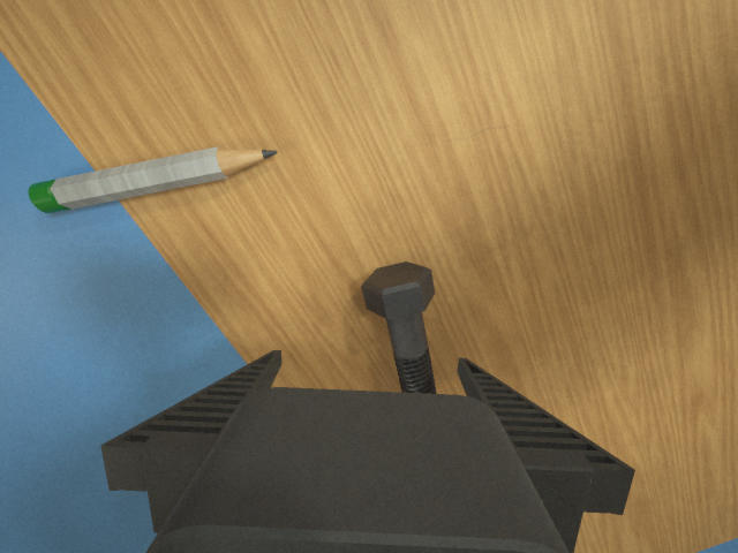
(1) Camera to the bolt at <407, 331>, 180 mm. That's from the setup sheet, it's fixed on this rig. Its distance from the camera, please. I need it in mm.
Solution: 180 mm from the camera.
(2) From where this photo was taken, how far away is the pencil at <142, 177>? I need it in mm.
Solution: 154 mm from the camera.
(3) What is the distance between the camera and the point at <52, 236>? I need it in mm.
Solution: 174 mm from the camera.
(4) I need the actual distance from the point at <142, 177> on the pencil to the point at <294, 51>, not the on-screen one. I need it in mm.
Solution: Straight line: 89 mm.
